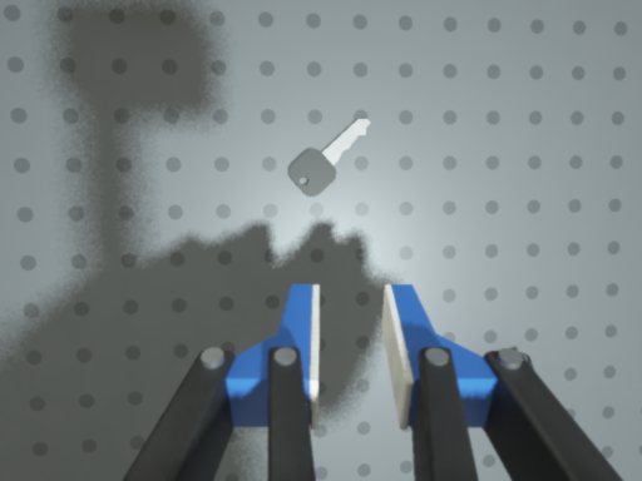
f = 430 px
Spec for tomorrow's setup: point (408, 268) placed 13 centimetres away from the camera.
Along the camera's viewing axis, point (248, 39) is 19 centimetres out.
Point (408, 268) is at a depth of 21 centimetres.
